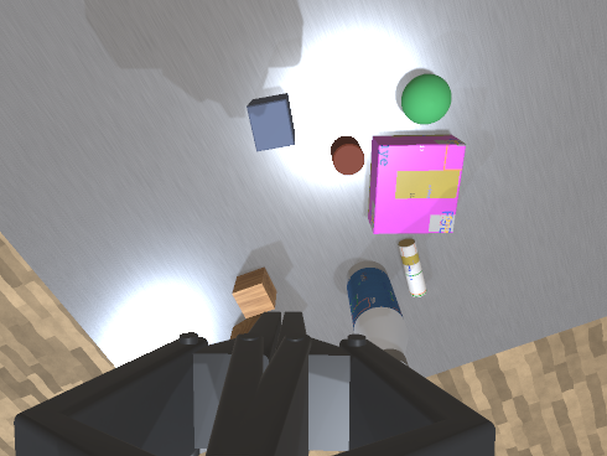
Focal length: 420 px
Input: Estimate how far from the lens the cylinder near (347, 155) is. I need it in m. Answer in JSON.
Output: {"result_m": 0.373}
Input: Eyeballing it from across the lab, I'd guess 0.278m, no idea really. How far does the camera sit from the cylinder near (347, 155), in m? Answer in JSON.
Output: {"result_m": 0.373}
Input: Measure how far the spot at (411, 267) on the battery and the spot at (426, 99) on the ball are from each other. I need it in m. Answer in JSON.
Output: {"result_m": 0.176}
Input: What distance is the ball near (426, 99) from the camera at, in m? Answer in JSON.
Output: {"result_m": 0.348}
